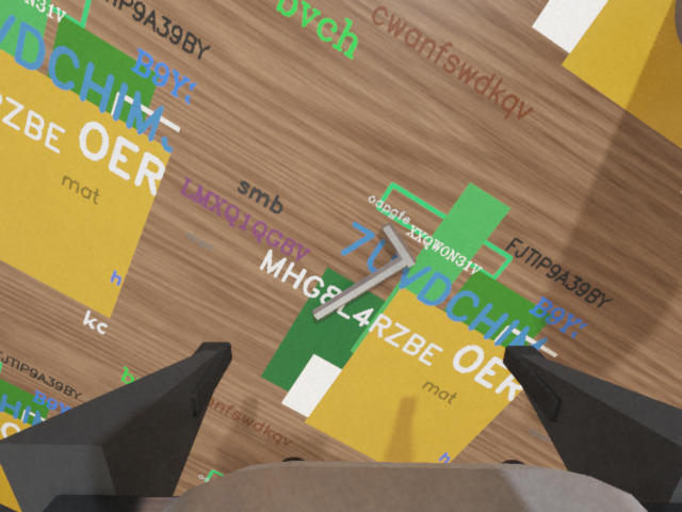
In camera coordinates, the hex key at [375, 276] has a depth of 179 millimeters.
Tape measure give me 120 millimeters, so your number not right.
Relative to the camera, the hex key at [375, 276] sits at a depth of 120 millimeters.
